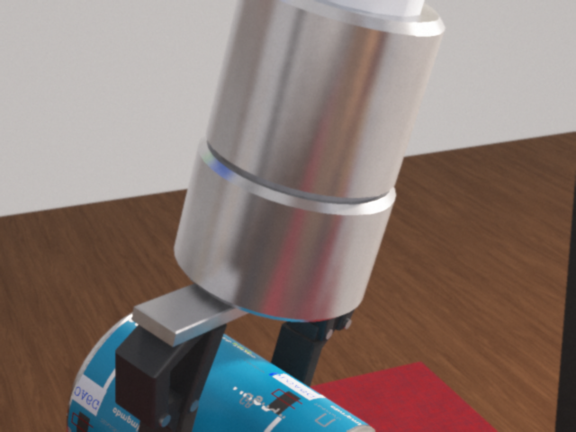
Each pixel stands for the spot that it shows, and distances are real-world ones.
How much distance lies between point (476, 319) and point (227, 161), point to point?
around 284 cm
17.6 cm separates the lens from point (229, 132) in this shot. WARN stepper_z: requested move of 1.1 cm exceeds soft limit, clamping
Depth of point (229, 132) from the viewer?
17.6 cm
